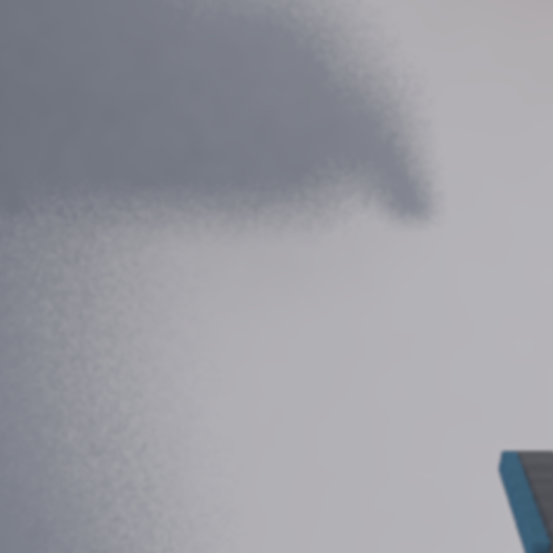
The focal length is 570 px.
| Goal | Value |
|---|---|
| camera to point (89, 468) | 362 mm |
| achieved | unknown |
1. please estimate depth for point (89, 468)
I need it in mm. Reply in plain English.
I'd estimate 185 mm.
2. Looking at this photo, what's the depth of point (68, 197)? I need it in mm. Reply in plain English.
I'd say 139 mm.
